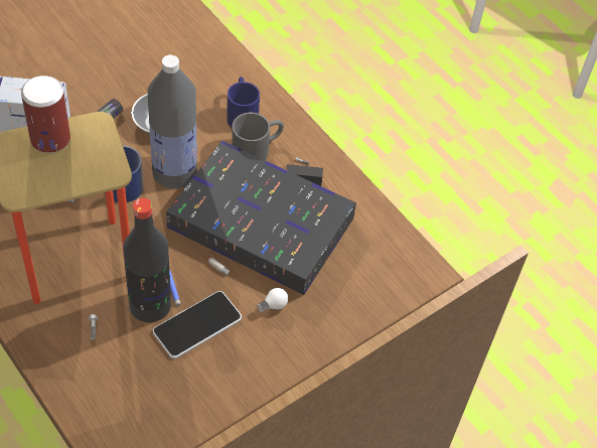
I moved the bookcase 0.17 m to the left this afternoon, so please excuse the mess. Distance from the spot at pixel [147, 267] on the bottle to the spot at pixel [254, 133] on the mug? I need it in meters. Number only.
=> 0.5
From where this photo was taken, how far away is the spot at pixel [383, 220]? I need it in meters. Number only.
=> 2.2
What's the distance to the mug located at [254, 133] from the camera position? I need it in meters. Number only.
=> 2.3
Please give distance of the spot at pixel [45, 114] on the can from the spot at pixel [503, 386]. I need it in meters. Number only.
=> 1.4
